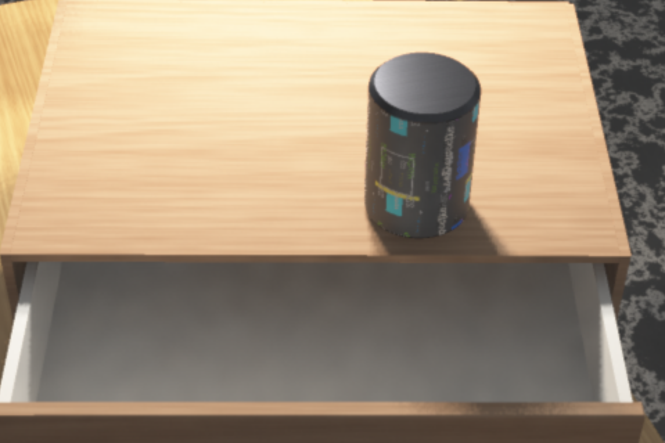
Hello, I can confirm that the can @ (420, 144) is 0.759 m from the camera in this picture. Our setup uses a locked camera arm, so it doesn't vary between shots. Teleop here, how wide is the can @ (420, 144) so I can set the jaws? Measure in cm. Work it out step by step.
Distance from the camera ~ 75.9 cm, as given
Endpoints: (366, 143), (474, 147)
Apparent size = sqrt((474 - 366)**2 + (147 - 143)**2) = 108 px
Focal length ~ 1410 px
Actual size = distance from the camera * apparent size / focal length = 75.9 * 108 / 1410 = 5.8 cm
